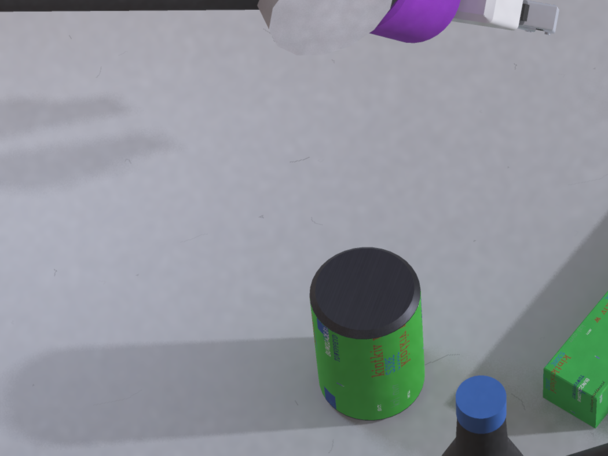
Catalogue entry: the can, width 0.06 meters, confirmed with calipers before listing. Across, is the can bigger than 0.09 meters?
no
